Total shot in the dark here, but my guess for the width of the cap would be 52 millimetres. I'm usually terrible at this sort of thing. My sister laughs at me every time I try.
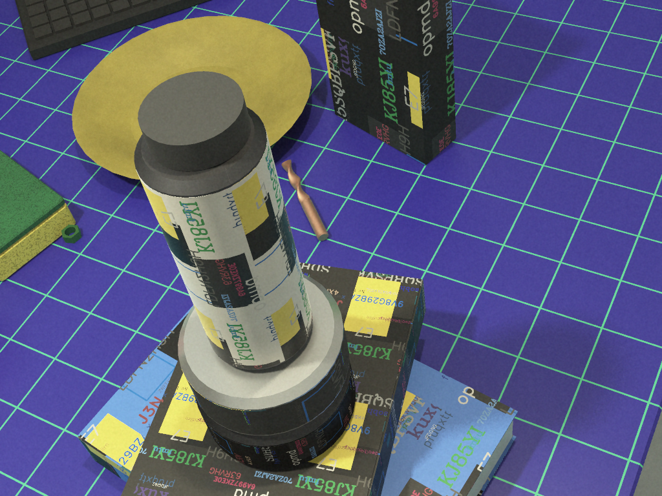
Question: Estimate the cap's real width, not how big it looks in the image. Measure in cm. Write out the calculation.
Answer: Distance ~ 33.8 cm
Opposite edges: (144, 138), (245, 104)
Span in the image = sqrt((245 - 144)**2 + (138 - 104)**2) = 107 px
Focal length ~ 910 px
Real span = distance * span in the image / focal length = 33.8 * 107 / 910 = 4.0 cm
